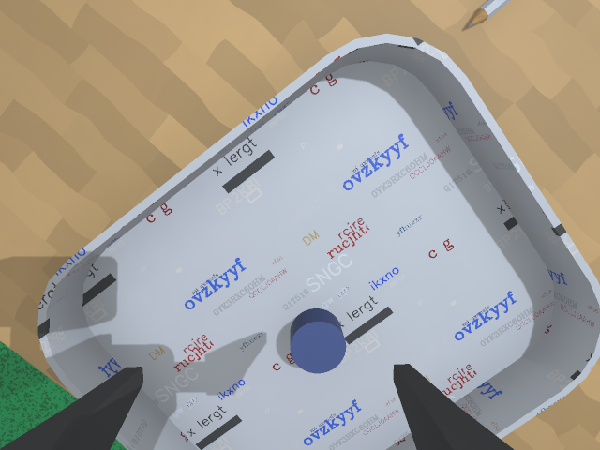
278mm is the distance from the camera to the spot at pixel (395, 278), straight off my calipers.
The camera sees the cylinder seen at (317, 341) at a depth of 261mm.
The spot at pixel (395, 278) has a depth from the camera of 278mm.
